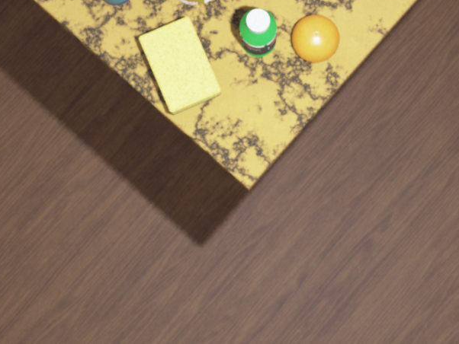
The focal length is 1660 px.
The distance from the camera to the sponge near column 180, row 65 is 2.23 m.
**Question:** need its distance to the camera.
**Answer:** 2.23 m

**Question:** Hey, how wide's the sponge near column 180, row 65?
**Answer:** approximately 0.07 m

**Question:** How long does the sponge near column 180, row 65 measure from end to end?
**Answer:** approximately 0.12 m

